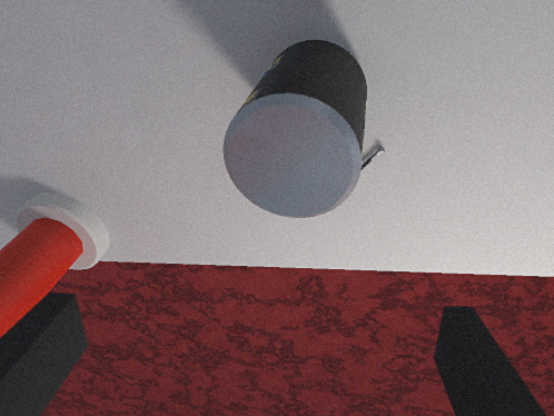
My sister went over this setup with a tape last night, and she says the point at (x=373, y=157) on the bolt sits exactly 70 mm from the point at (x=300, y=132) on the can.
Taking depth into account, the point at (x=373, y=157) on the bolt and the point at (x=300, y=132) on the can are 70 mm apart.
